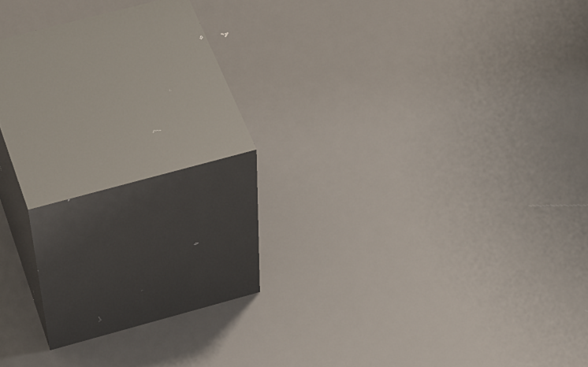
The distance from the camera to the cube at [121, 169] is 33.4 centimeters.
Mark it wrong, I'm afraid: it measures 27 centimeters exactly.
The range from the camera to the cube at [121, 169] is 27 centimeters.
